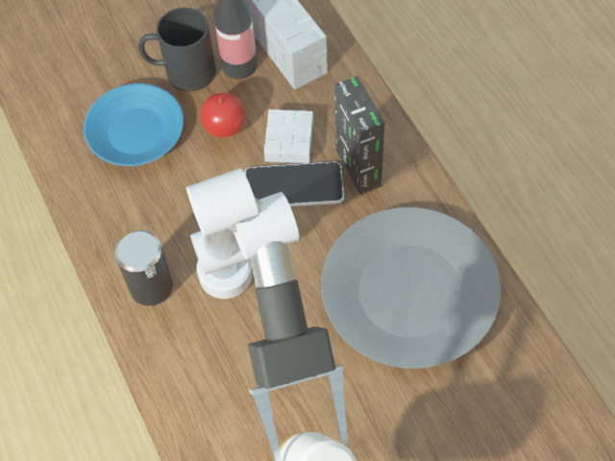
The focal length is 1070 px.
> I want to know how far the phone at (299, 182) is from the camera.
About 1.69 m.
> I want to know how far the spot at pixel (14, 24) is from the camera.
About 1.88 m.
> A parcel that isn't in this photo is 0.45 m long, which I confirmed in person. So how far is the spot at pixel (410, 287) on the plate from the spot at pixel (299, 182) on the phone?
About 0.25 m.
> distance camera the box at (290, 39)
About 1.72 m.
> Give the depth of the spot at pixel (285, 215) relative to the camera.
About 1.26 m.
